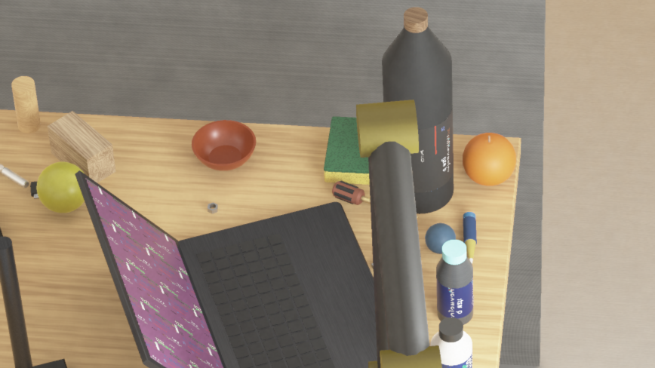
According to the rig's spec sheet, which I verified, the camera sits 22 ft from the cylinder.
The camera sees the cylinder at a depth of 22 ft.
